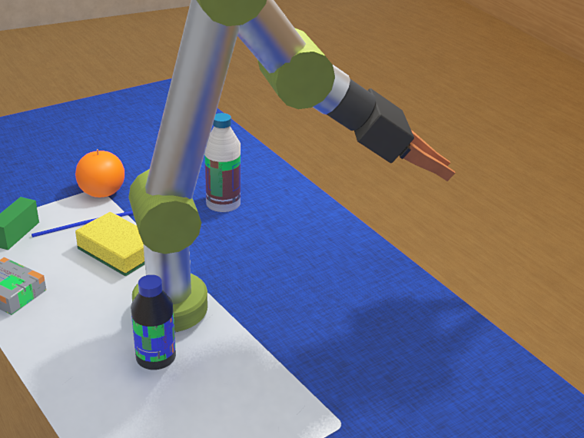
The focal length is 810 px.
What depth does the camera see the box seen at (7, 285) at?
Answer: 117.5 cm
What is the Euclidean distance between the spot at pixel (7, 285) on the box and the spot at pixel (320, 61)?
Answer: 55.2 cm
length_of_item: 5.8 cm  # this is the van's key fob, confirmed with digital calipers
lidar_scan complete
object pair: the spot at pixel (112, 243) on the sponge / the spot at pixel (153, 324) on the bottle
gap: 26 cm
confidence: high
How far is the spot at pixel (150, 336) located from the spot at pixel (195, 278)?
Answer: 16.2 cm
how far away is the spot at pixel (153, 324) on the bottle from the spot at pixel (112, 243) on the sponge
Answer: 26 cm
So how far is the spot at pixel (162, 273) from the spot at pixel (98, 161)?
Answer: 36.3 cm
